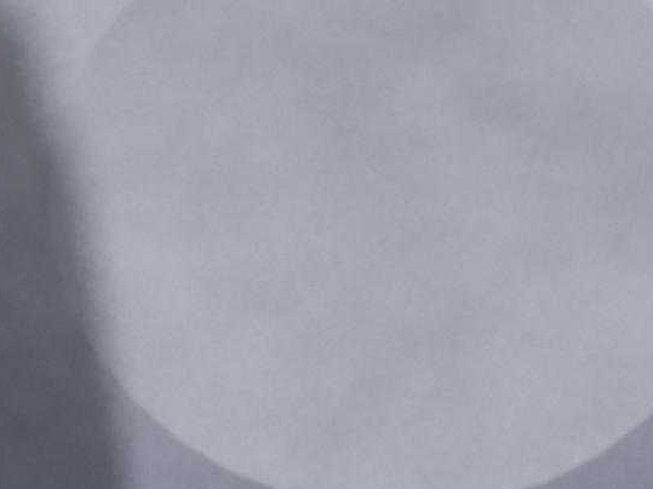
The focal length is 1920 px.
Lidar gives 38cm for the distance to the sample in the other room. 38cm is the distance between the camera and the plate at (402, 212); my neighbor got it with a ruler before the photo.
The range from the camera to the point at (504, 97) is 39.2cm.
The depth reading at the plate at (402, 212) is 38cm.
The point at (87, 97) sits 39cm from the camera.
